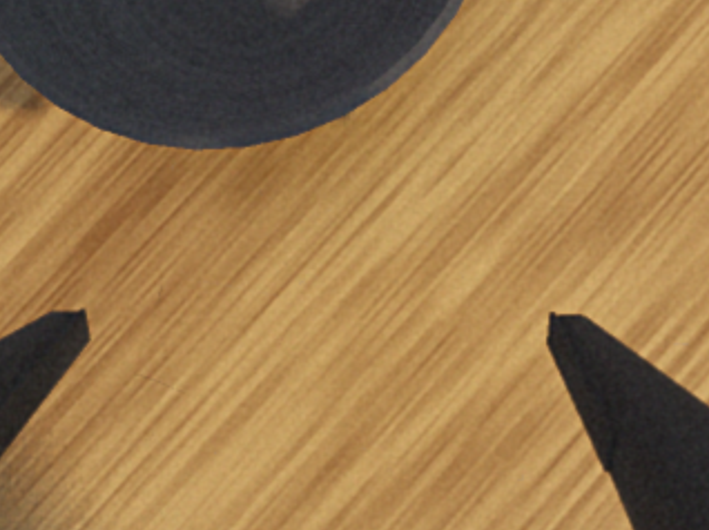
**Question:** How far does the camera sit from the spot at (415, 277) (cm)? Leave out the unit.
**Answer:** 17.6

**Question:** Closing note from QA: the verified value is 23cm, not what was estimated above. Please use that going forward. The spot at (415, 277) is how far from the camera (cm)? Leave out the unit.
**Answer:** 23

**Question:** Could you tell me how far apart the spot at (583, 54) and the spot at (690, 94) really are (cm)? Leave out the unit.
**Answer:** 4.1

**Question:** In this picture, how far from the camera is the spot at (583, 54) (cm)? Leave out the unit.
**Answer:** 22.6

